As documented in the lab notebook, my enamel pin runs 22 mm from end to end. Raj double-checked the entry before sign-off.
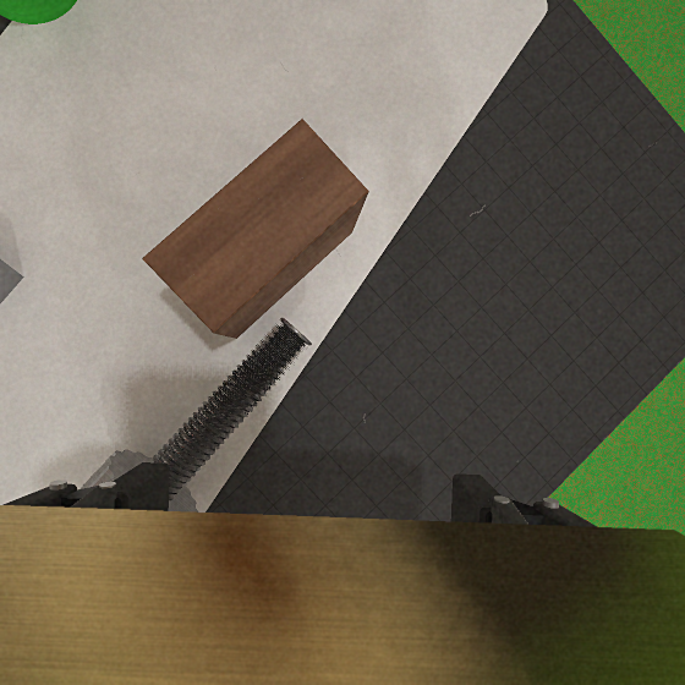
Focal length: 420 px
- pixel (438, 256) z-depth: 231 mm
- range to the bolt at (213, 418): 188 mm
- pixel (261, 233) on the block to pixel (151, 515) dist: 115 mm
